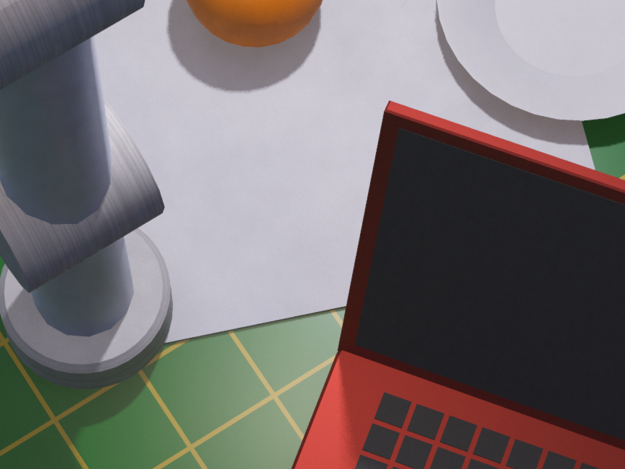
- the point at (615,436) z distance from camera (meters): 1.42
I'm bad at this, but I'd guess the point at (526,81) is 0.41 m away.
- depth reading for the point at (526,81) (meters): 1.51
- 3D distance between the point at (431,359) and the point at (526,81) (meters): 0.19
